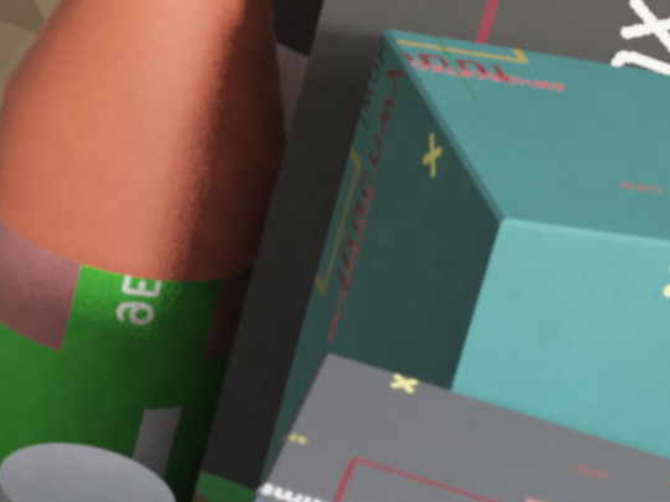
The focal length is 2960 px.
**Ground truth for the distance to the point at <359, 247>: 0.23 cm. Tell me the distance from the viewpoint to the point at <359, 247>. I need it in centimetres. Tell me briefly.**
It looks closer to 50.1 cm, so I'd double-check that 0.23 cm.

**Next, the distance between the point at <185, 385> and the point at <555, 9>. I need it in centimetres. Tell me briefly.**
The distance is about 13.2 cm.

